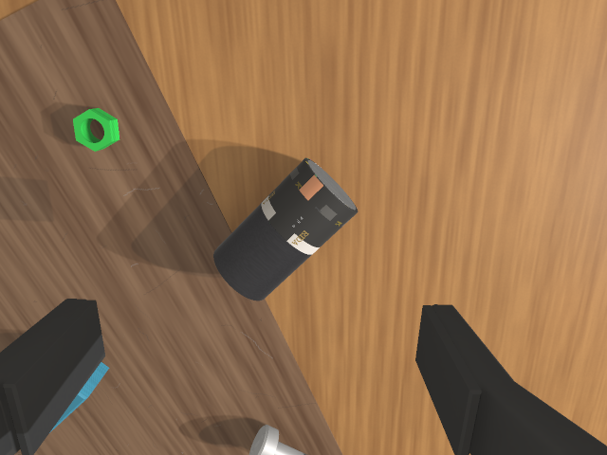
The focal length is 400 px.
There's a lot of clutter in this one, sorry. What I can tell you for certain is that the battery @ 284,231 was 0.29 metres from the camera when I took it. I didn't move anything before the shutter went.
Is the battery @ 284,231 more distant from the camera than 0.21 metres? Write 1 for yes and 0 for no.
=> 1
